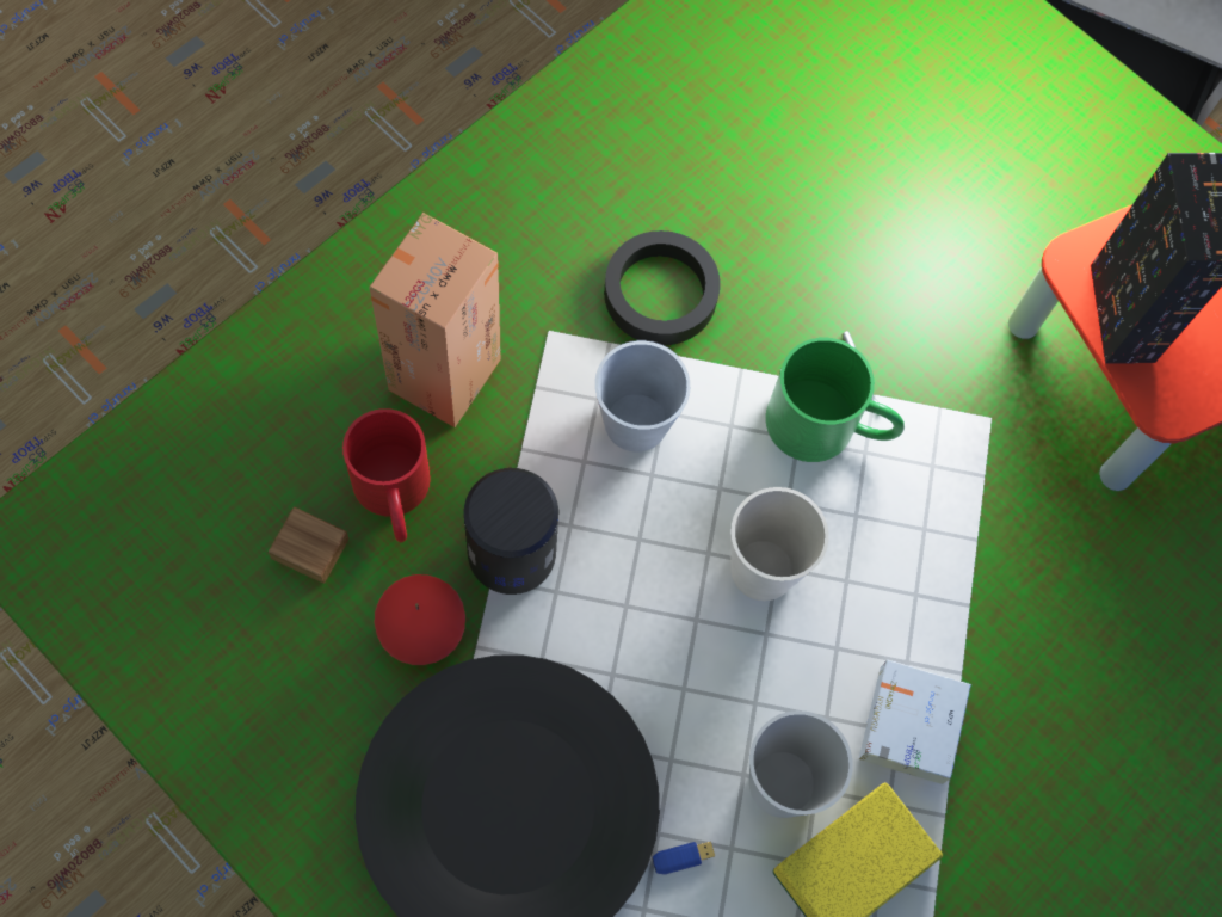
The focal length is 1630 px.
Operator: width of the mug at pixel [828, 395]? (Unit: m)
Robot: 0.09
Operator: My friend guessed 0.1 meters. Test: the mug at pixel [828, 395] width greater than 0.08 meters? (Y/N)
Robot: Y
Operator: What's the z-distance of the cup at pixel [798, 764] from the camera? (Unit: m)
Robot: 1.32
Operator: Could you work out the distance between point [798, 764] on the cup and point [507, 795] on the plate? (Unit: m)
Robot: 0.23
